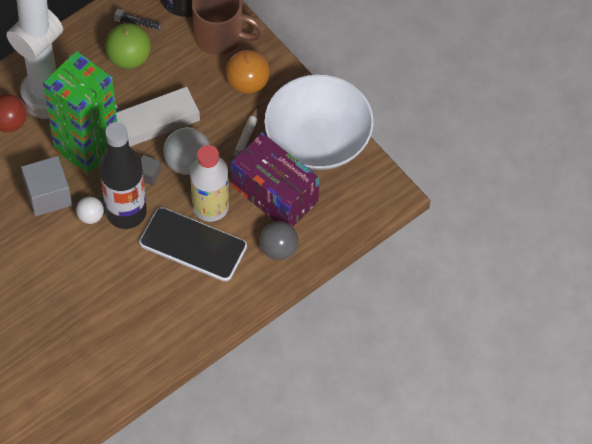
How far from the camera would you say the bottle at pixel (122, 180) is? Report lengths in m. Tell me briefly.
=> Its depth is about 3.13 m.
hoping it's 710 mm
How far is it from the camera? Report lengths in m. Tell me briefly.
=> I'd estimate 3.13 m.
